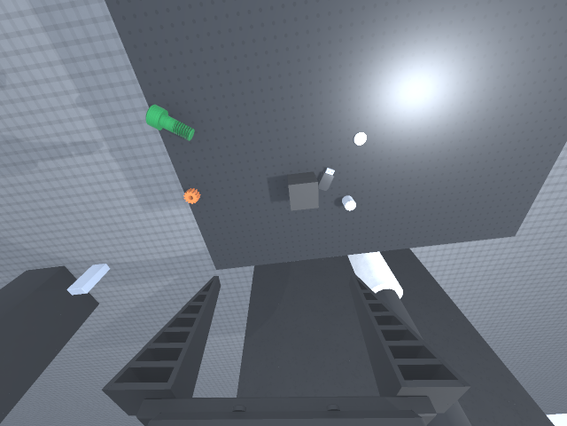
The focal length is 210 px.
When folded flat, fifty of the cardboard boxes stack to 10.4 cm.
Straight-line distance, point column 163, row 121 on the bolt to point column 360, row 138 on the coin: 29.9 cm.
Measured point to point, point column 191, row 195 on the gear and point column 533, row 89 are 55.8 cm apart.
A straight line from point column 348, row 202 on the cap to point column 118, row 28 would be 40.7 cm long.
